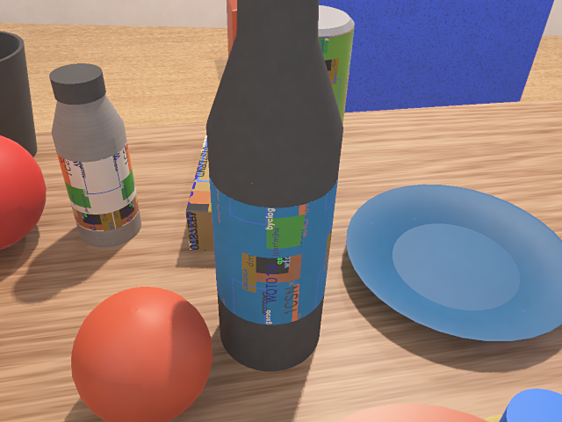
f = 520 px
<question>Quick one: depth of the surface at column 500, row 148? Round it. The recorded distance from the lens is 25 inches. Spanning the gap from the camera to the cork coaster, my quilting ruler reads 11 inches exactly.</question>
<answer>25 inches from the camera.</answer>
